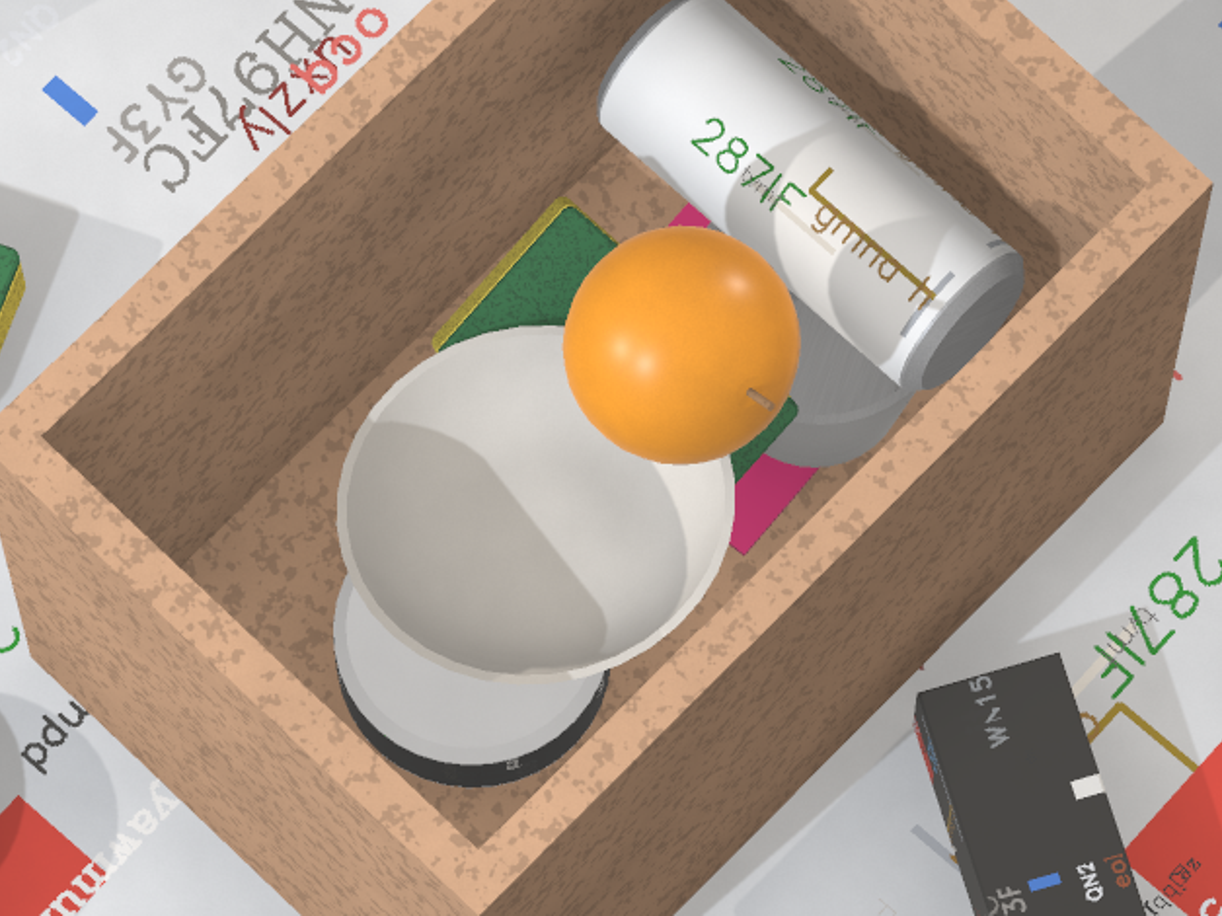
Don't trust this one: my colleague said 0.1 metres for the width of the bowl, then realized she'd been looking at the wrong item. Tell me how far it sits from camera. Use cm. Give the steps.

Real span ≈ 11.4 cm
Opposite edges: (376, 403), (671, 631)
Apparent span = √((671 - 376)² + (631 - 403)²) = 373 px
Focal length ≈ 7700 px
Depth = focal length · real span / apparent span = 7700 · 11.4 / 373 = 235.3 cm
